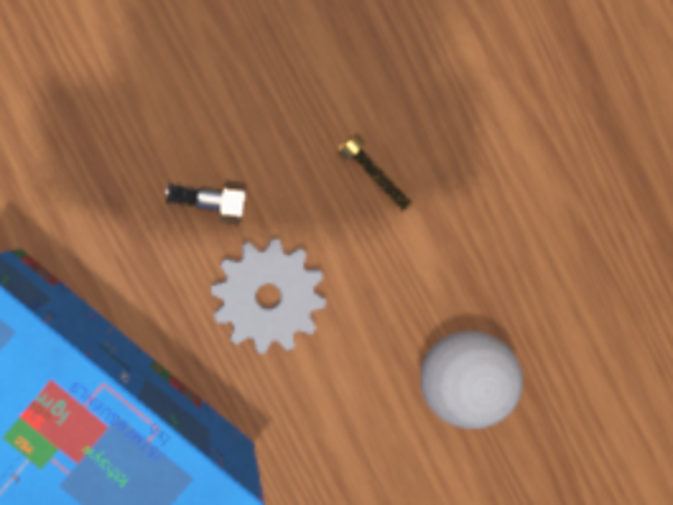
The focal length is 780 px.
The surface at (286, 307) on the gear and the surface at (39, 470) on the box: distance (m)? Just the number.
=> 0.122
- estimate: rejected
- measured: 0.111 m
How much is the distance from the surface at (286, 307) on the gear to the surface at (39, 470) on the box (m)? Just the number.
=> 0.111
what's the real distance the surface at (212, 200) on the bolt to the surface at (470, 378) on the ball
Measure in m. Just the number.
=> 0.112
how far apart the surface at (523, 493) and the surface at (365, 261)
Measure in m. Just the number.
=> 0.114
